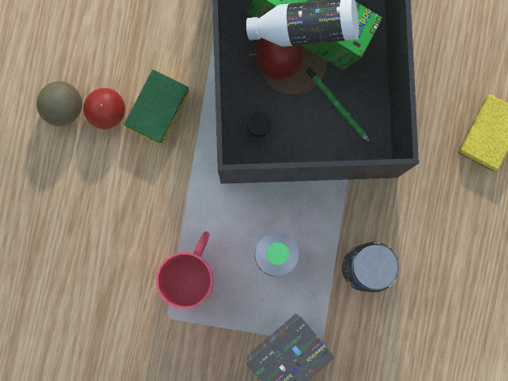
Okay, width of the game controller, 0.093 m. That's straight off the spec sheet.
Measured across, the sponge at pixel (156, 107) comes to 0.06 m.
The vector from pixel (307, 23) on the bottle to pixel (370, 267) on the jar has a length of 0.34 m.
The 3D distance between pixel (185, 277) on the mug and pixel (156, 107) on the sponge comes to 0.25 m.
